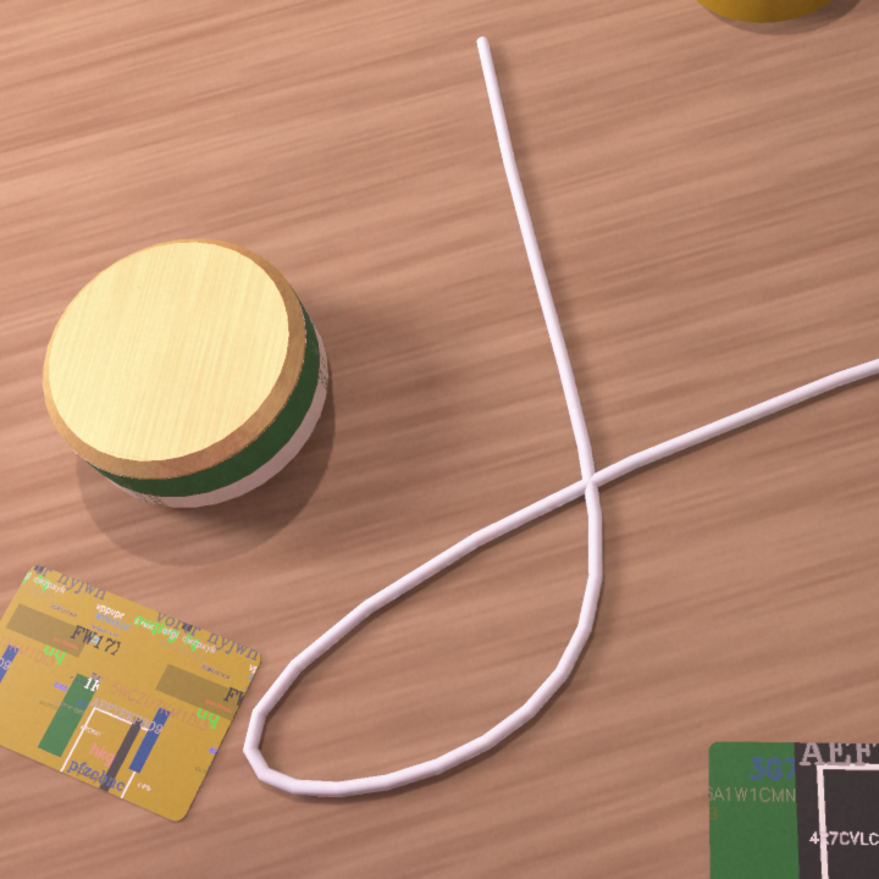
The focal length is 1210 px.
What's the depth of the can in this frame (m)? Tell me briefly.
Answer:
0.377 metres or so.
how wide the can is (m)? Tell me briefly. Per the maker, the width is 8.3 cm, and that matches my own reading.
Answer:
0.083 metres
